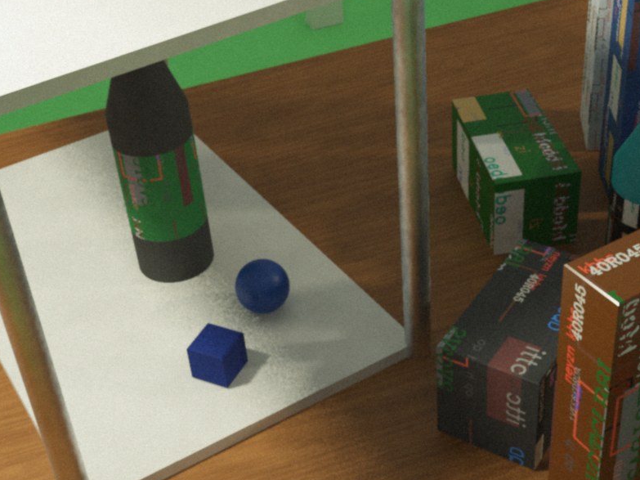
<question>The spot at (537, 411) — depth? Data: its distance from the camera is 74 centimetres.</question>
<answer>74 centimetres.</answer>
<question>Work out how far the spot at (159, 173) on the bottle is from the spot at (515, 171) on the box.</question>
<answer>31 centimetres.</answer>
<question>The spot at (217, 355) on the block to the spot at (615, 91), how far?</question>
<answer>44 centimetres.</answer>
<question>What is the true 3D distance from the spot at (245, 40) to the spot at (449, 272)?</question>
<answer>244 centimetres.</answer>
